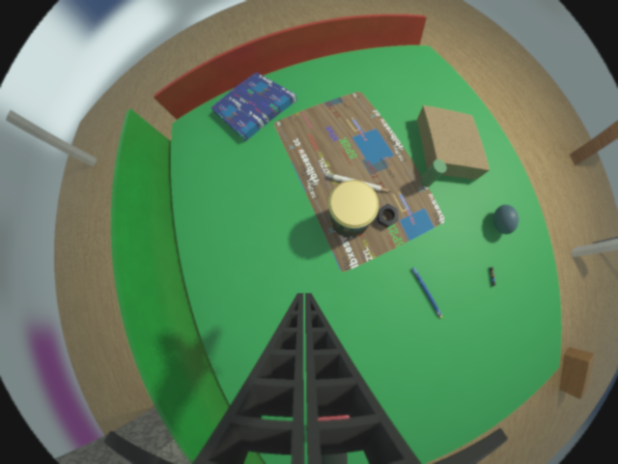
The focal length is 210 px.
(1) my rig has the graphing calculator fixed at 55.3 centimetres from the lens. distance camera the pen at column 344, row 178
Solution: 41 centimetres
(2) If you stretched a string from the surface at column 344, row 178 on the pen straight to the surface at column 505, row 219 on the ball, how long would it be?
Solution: 36.2 centimetres
